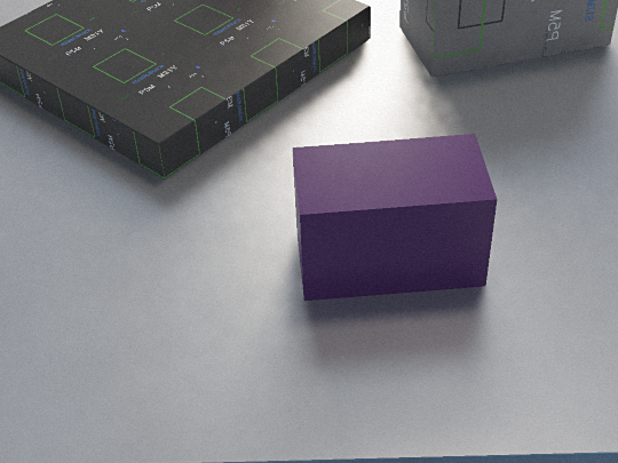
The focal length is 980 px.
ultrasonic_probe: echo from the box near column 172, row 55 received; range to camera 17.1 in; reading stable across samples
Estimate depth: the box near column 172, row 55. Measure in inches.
17.1 in
